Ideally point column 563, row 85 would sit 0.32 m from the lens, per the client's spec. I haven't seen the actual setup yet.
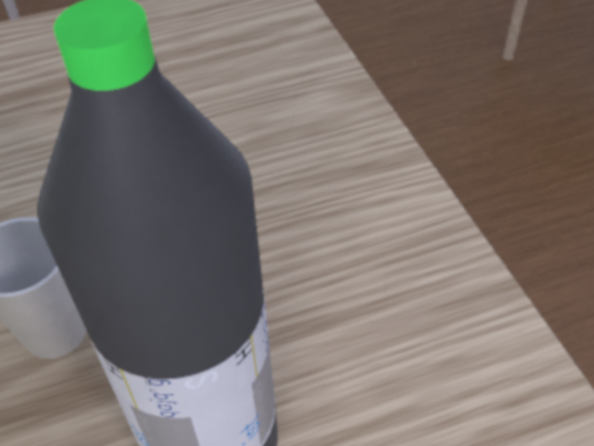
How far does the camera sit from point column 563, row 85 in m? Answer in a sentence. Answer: Seen from the camera, point column 563, row 85 lies at a depth of 1.96 m.
